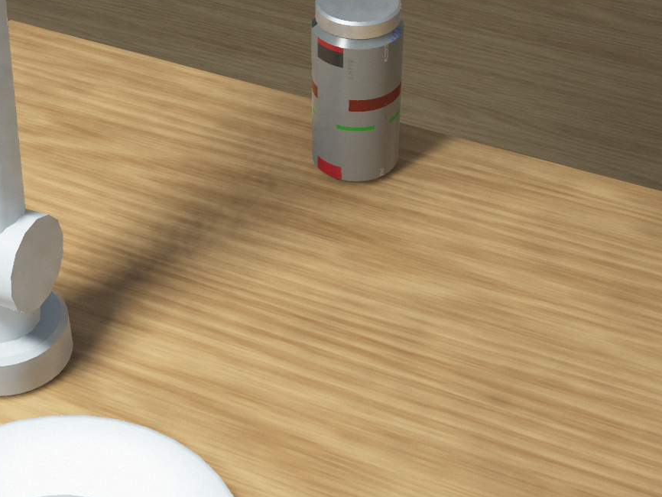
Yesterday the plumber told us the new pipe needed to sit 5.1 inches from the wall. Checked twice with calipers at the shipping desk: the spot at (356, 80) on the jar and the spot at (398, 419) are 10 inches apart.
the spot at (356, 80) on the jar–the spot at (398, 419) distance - 10 inches.
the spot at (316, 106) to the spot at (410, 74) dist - 52.7 inches.
